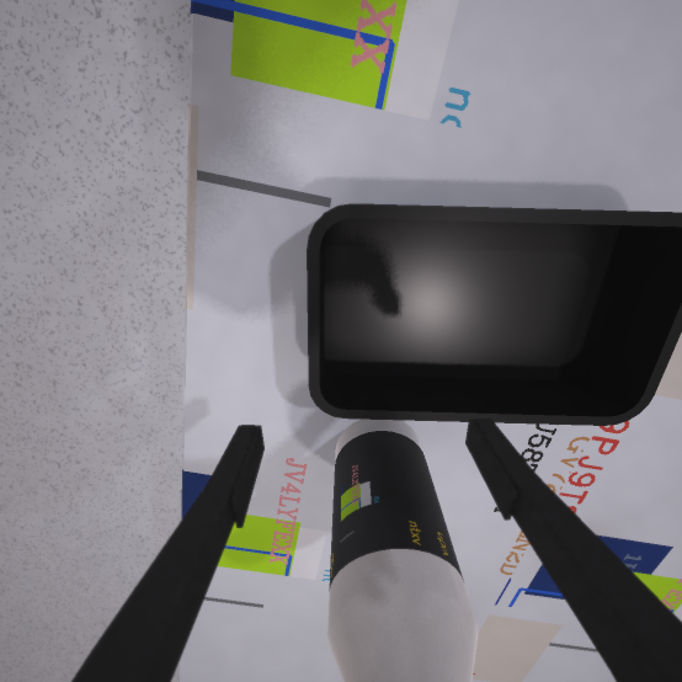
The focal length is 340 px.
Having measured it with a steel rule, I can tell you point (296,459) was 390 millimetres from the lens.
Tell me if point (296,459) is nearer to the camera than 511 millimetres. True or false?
true
